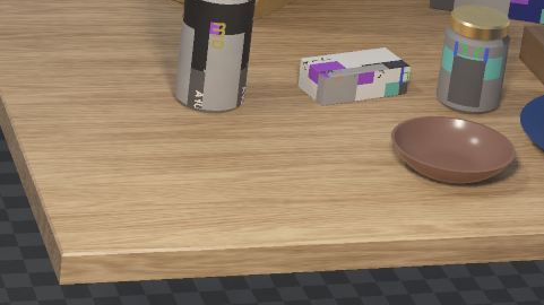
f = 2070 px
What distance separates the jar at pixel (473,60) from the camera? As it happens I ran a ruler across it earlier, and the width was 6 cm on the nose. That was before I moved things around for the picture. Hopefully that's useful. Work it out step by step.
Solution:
Real size = 6.0 cm (given)
Edges: (442, 54), (505, 65)
Apparent size = sqrt((505 - 442)^2 + (65 - 54)^2) = 64 px
Depth = focal length * real size / apparent size = 2070 * 6.0 / 64 = 194.1 cm
